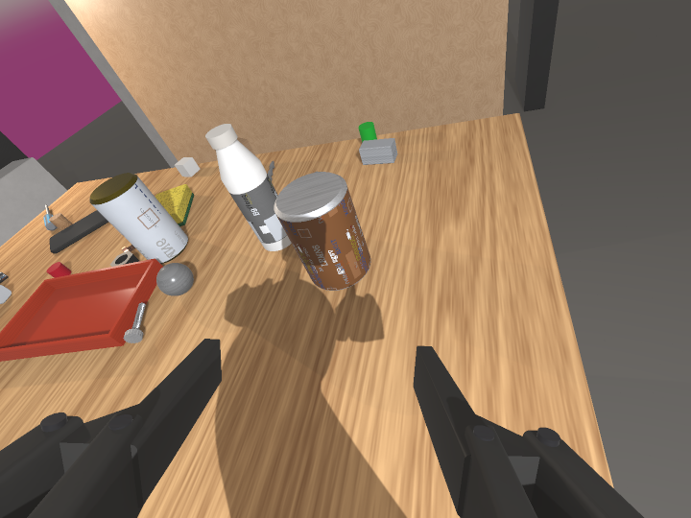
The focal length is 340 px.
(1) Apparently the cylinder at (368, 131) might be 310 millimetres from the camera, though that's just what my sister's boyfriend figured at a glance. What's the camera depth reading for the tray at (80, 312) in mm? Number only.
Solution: 476
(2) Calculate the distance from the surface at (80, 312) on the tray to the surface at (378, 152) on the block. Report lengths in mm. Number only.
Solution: 487
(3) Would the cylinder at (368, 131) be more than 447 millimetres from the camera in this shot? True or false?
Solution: true
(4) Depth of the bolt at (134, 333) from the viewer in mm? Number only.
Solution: 395
